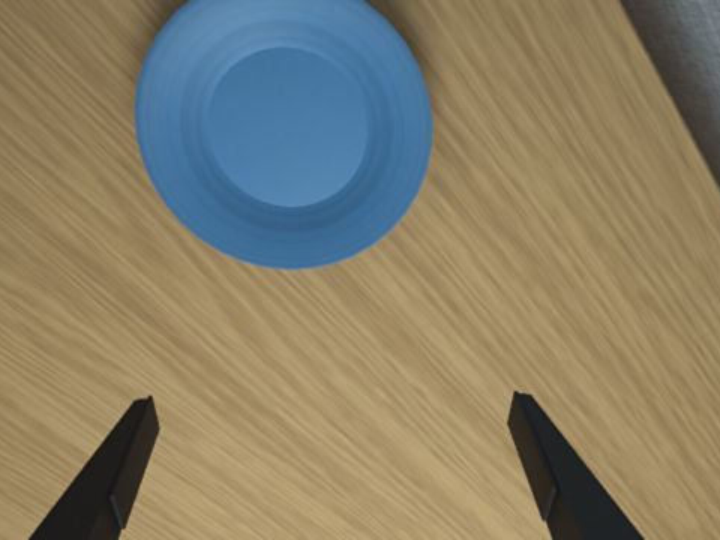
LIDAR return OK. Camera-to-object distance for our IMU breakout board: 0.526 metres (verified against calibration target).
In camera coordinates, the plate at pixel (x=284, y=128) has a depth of 0.334 metres.
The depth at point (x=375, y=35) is 0.296 metres.
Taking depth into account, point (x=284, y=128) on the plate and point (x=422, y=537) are 0.408 metres apart.
